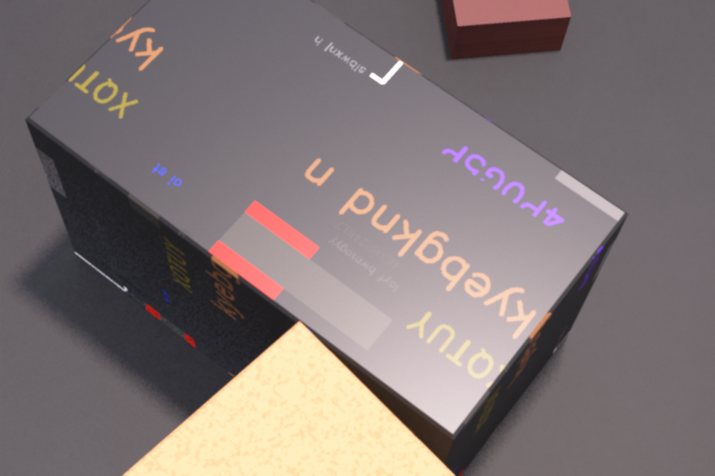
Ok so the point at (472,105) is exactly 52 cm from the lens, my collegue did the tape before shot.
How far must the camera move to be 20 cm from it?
32 cm.
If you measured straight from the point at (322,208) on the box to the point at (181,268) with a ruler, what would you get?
Approx. 5.1 cm.
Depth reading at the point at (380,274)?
Approx. 37.9 cm.
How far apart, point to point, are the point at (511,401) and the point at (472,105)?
Approx. 12.8 cm.
